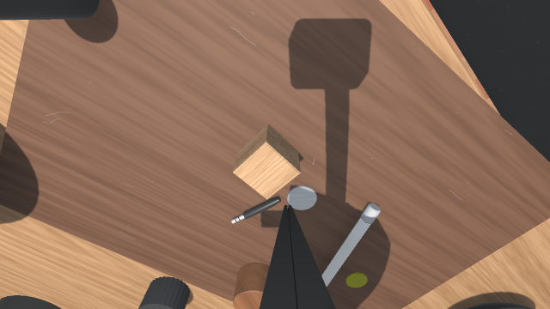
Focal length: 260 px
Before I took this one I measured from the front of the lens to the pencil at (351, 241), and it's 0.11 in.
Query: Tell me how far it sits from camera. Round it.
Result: It looks closer to 9 in, so I'd double-check that 0.11 in.
